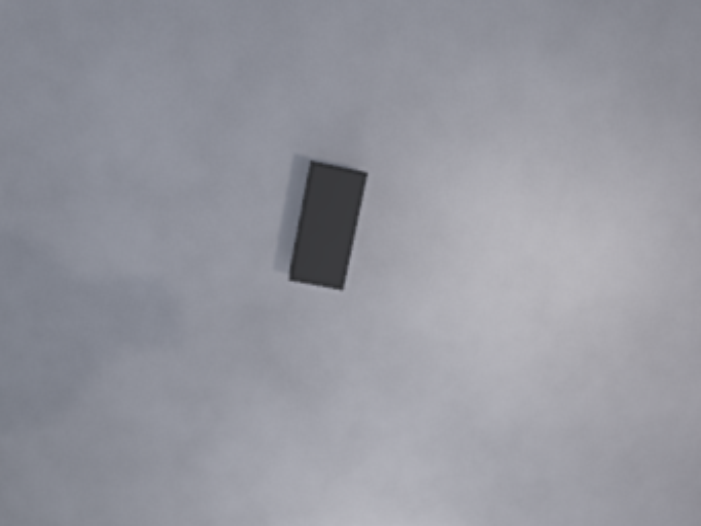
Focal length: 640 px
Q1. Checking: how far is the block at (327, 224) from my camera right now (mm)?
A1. 257 millimetres.

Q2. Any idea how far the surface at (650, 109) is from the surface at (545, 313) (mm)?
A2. 97 millimetres.

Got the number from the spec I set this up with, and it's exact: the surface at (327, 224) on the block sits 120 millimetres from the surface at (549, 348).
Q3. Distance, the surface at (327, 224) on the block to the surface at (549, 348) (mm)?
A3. 120 millimetres.

